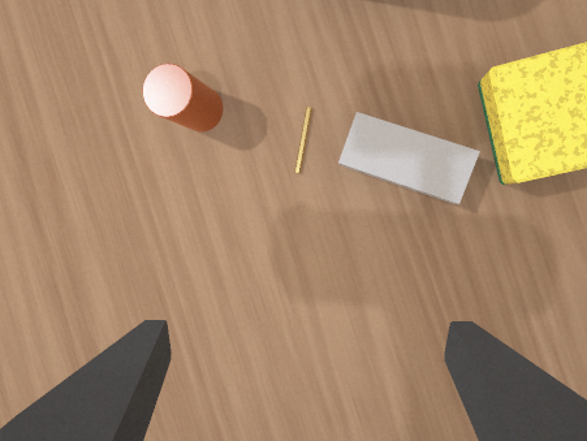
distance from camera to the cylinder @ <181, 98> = 26.2 cm
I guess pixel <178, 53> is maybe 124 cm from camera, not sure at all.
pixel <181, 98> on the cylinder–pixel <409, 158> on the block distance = 14.2 cm
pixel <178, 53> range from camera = 32 cm
